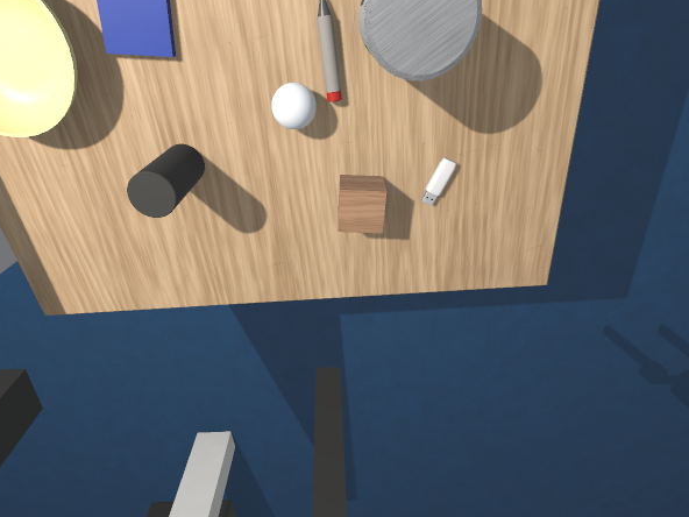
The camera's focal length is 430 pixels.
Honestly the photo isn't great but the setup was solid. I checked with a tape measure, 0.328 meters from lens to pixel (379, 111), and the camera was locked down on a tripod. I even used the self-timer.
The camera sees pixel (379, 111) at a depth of 0.328 meters.
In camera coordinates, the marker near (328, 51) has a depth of 0.297 meters.
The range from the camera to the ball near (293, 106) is 0.294 meters.
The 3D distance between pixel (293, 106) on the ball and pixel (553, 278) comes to 1.012 meters.
